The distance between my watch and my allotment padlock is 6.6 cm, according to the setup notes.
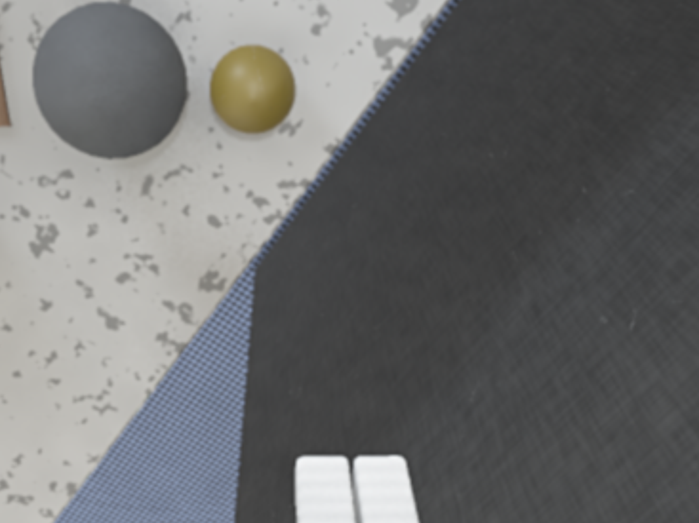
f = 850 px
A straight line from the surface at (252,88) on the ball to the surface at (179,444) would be 102.4 cm long.
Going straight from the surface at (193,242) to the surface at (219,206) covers 2.5 cm.
